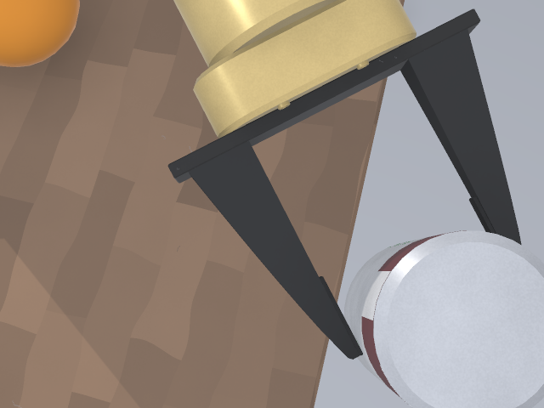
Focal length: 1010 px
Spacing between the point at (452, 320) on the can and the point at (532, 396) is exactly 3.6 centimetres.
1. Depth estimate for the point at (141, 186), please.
roughly 52.2 centimetres
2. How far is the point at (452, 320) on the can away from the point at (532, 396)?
3.6 centimetres
